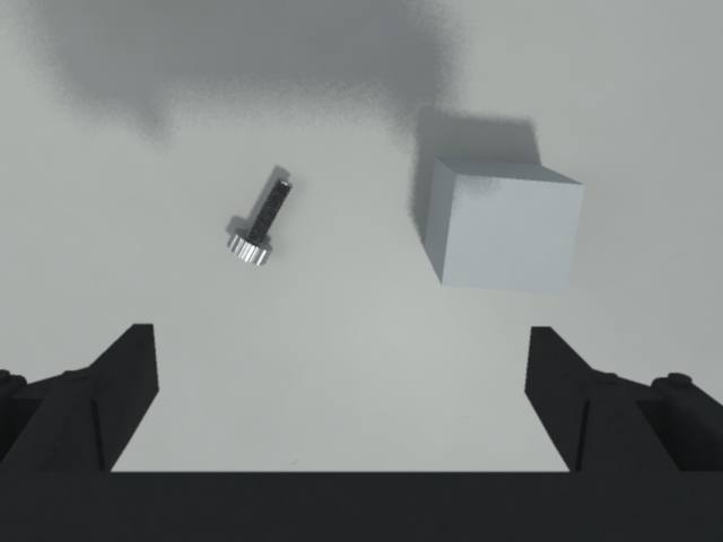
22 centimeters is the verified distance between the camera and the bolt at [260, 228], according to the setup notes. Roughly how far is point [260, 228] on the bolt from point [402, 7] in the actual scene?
Straight line: 9 centimeters.
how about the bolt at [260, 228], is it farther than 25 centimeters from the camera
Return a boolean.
False
